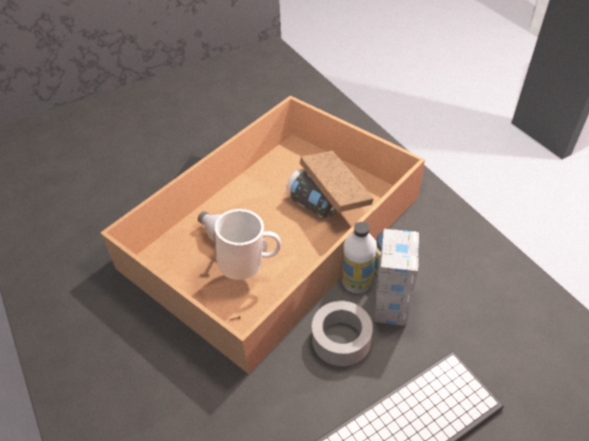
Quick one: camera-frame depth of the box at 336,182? 49.8 inches
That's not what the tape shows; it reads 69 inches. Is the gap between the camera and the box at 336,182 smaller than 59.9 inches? No
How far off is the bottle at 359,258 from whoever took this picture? 60.1 inches
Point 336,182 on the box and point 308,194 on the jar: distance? 3.9 inches
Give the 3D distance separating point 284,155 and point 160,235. 21.4 inches
